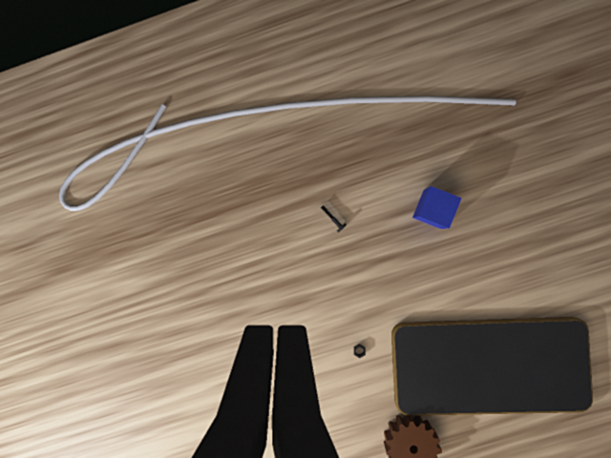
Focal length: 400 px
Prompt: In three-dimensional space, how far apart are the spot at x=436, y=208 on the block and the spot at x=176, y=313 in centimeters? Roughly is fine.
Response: 24 cm

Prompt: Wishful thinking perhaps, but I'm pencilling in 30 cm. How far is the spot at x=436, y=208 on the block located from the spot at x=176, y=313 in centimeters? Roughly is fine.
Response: 24 cm

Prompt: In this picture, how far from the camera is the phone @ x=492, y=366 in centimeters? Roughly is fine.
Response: 33 cm

